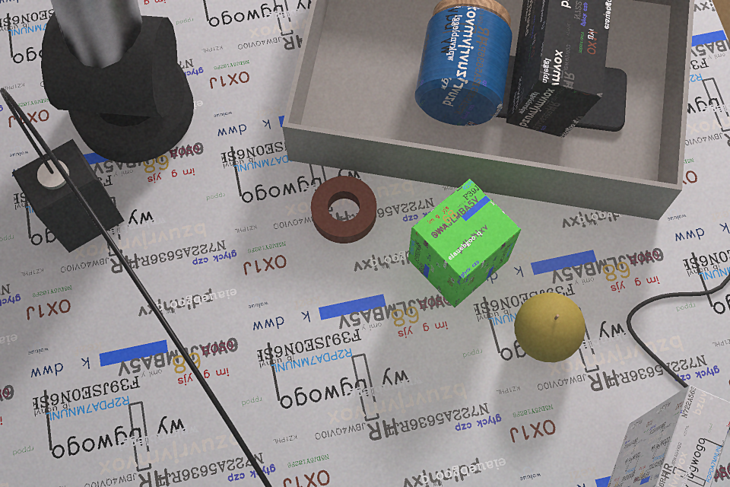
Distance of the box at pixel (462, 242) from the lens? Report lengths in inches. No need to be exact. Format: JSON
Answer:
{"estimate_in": 33}
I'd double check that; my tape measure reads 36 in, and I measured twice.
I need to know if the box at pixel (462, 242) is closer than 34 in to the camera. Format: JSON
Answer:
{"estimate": false}
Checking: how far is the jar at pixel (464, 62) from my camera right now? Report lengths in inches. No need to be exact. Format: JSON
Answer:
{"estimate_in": 39}
